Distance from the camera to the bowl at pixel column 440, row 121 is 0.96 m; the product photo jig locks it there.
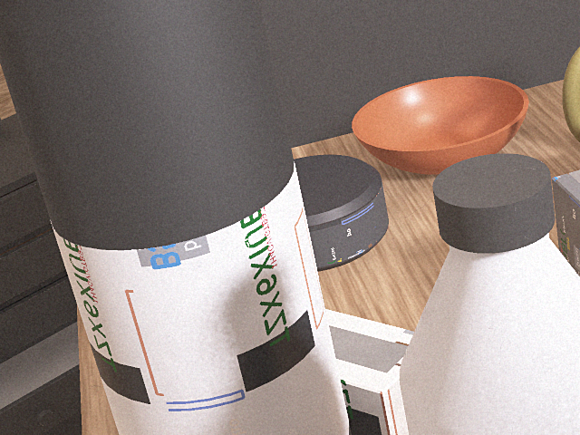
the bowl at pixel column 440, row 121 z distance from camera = 0.96 m.
